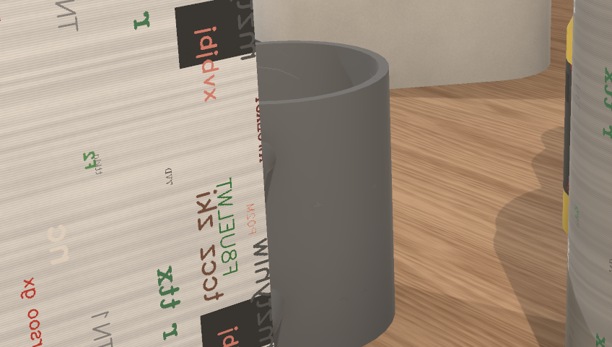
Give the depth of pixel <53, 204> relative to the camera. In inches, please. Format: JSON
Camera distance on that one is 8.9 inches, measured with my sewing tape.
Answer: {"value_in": 8.9}
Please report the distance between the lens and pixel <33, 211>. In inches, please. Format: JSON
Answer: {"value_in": 8.8}
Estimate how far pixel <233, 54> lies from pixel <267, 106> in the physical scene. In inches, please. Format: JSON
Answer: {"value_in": 4.6}
